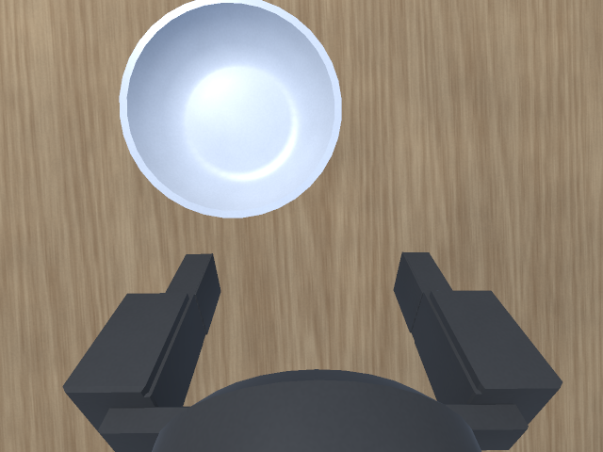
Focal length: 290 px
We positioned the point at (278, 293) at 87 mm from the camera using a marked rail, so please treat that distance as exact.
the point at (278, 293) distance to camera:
87 mm.
